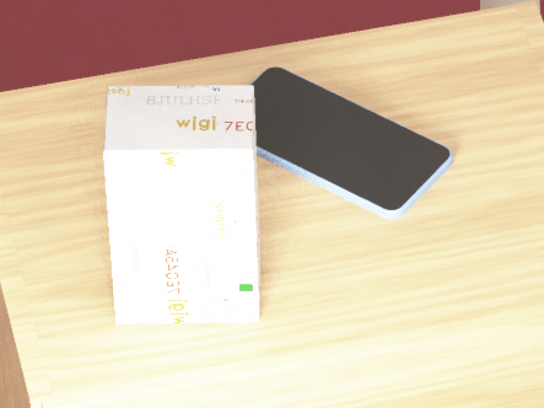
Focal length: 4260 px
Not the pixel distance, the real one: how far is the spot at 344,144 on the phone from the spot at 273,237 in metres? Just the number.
0.09
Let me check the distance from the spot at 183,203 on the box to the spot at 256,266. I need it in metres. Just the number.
0.07
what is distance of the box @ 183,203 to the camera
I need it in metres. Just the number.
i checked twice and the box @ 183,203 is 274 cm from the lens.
2.74
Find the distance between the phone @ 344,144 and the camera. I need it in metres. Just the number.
2.92
